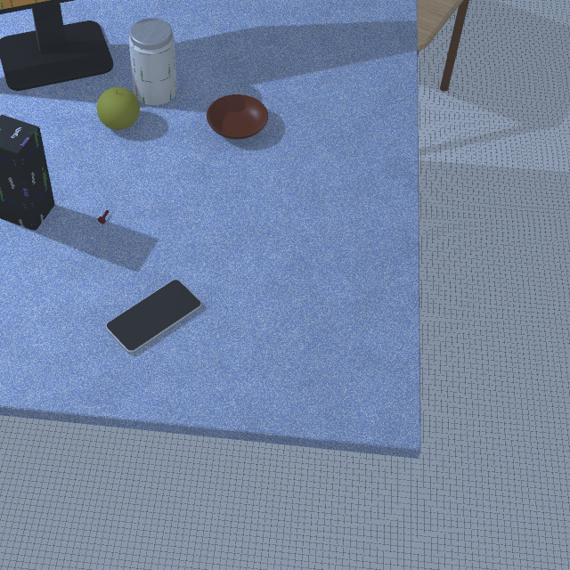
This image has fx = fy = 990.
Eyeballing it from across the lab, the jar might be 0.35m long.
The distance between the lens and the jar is 1.87m.
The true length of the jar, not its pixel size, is 0.16m.
